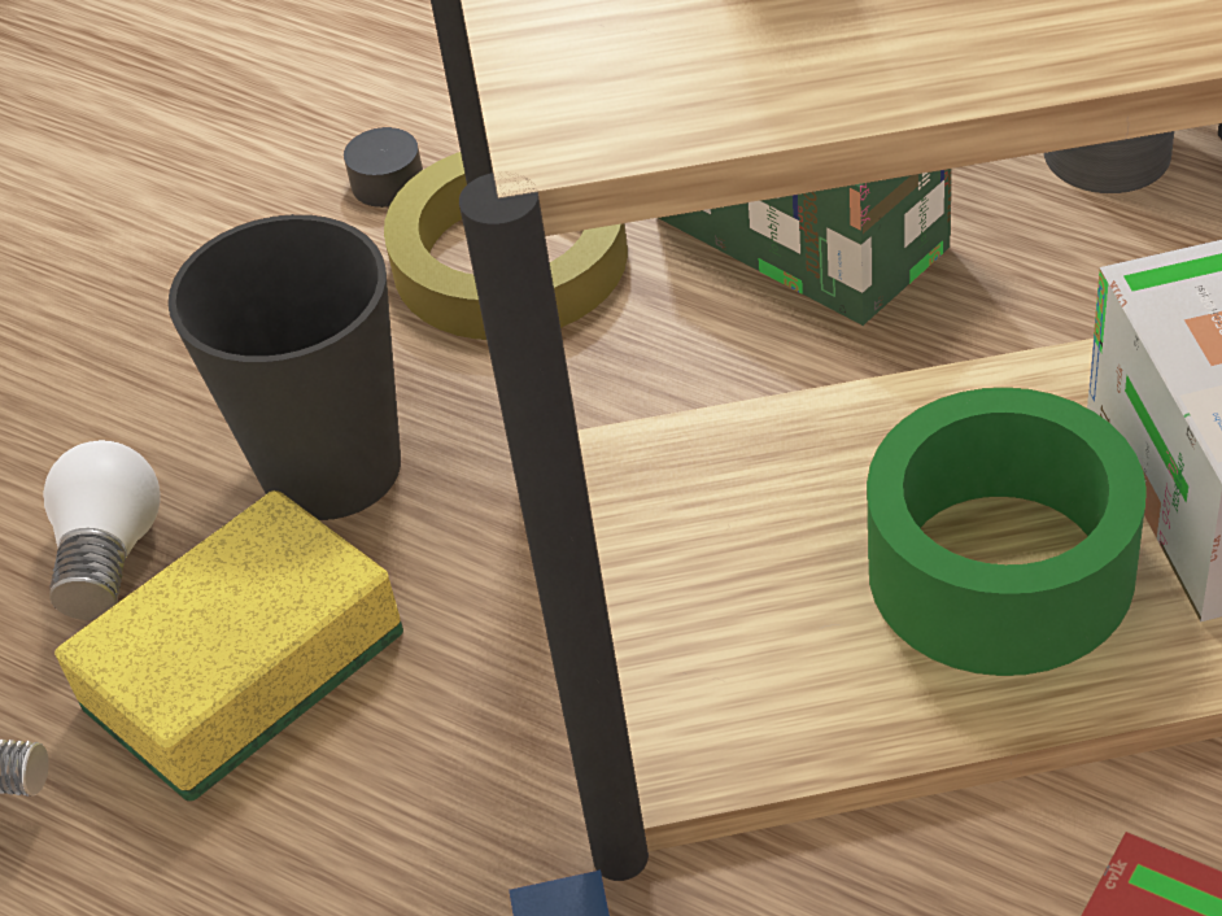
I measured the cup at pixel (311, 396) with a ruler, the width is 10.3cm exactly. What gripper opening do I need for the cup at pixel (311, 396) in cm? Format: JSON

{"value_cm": 10.3}

